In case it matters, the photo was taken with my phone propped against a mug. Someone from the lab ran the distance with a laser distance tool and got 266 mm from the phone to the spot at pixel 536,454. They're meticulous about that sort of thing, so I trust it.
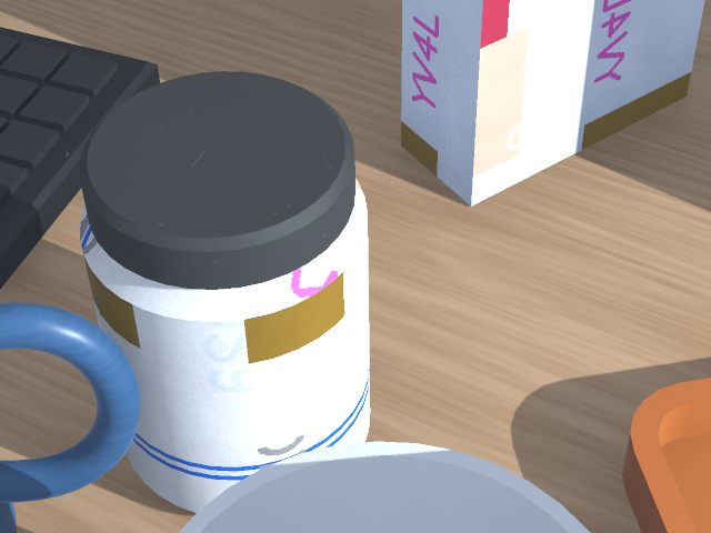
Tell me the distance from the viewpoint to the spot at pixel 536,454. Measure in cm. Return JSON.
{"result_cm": 26.6}
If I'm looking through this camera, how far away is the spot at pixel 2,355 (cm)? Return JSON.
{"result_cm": 28.6}
